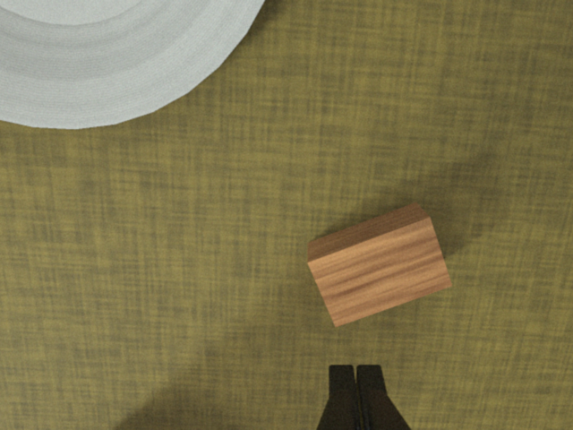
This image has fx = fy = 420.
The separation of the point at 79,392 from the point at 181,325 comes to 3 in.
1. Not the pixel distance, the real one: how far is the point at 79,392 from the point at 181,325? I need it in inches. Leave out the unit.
3
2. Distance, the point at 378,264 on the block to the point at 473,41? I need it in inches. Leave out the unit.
4
